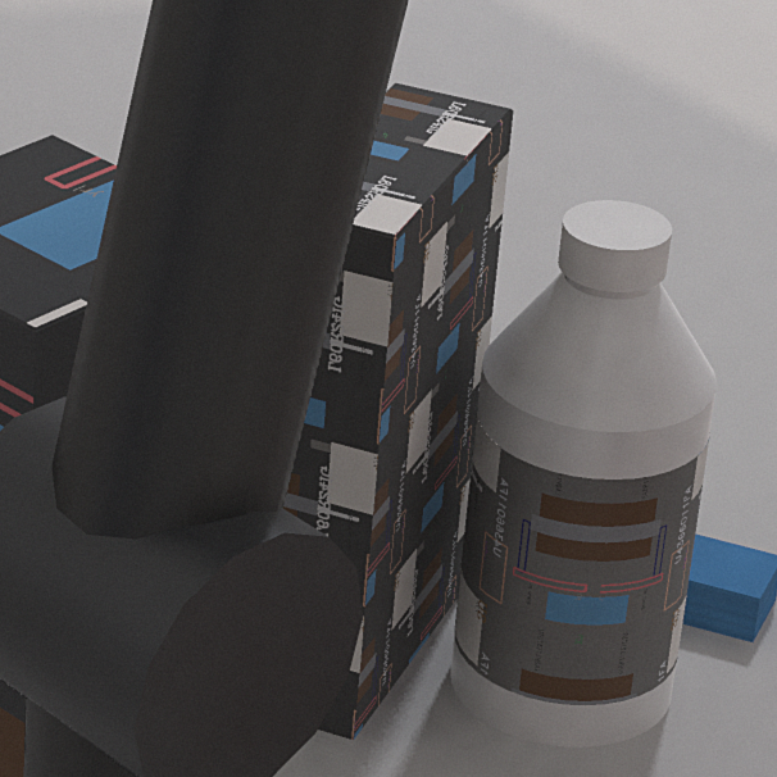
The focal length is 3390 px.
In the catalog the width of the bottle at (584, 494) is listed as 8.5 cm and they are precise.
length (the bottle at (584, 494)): 21 cm
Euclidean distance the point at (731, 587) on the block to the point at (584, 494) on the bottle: 14.5 cm
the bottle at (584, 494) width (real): 8.5 cm
